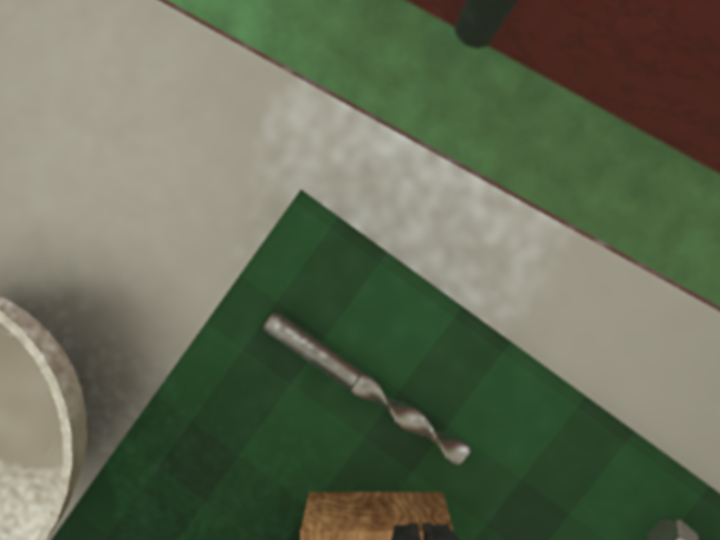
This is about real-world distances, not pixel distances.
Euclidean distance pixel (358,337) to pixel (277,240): 50mm
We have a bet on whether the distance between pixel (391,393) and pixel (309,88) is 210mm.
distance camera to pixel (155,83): 229mm
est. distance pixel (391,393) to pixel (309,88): 125mm
